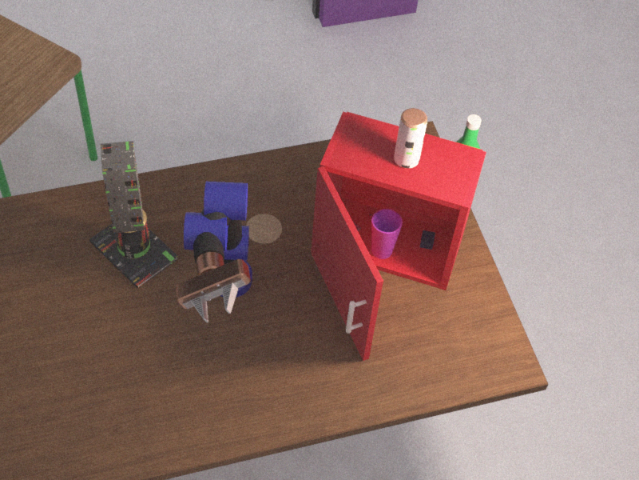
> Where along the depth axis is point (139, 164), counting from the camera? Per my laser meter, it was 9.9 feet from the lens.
According to the information above, 9.9 feet.
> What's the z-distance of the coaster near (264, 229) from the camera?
That's 6.8 feet.
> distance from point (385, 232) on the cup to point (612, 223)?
4.1 feet
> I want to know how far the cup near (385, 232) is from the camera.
6.4 feet from the camera.
